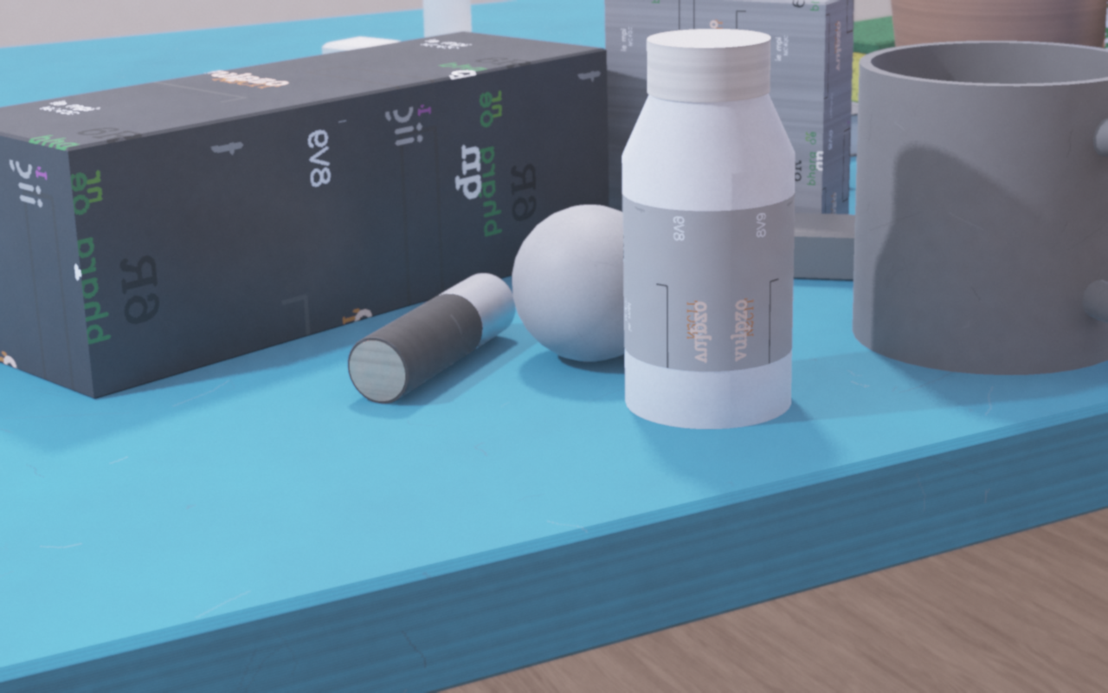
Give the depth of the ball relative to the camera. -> about 19in
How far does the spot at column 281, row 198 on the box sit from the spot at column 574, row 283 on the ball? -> about 4in
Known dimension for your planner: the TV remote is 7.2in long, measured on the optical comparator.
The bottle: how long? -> about 4in
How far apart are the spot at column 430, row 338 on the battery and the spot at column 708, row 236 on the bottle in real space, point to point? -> about 3in
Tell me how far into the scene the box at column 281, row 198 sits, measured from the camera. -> about 21in
